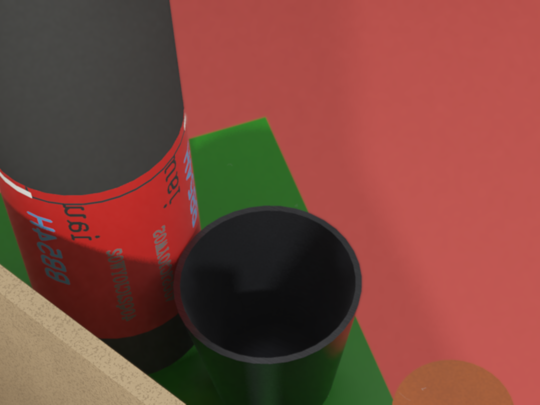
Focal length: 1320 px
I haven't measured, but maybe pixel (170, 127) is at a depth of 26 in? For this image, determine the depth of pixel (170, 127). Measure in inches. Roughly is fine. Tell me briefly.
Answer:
It's roughly 22 in from the lens.
